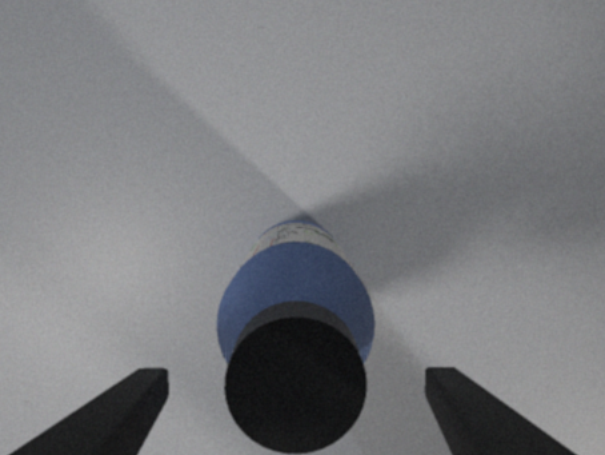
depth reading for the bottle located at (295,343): 9.9 centimeters
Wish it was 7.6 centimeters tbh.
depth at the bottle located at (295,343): 9.9 centimeters
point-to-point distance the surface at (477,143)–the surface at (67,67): 19.6 centimeters
